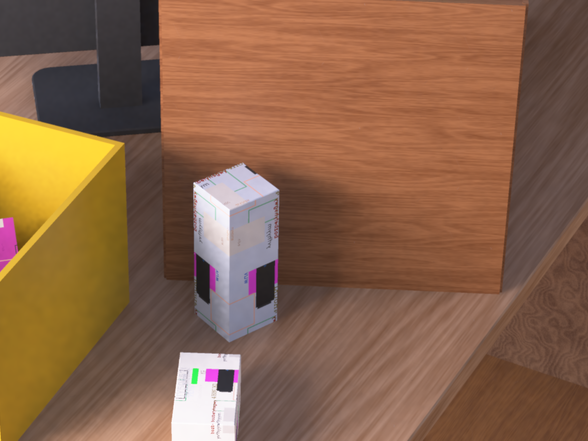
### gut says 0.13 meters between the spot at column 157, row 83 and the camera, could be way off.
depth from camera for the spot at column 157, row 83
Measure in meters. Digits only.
2.89

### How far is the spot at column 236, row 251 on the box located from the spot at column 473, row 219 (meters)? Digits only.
0.29

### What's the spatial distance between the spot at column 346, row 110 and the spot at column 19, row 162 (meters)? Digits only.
0.38

